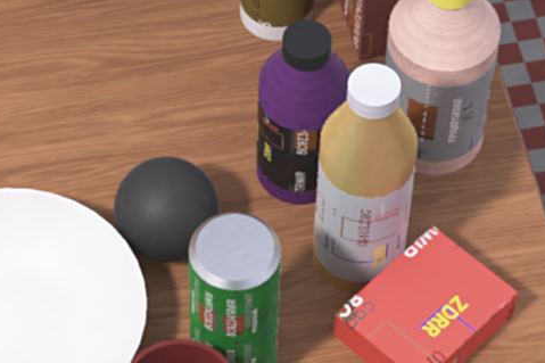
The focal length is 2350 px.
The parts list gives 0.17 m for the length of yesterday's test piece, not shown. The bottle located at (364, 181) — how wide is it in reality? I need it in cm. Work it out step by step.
Distance from the camera ≈ 140.0 cm
Edge pixels: (319, 173), (412, 184)
Size in the image = √((412 - 319)² + (184 - 173)²) = 94 px
Physical size = distance from the camera × size in the image / focal length = 140.0 × 94 / 2350 = 5.6 cm
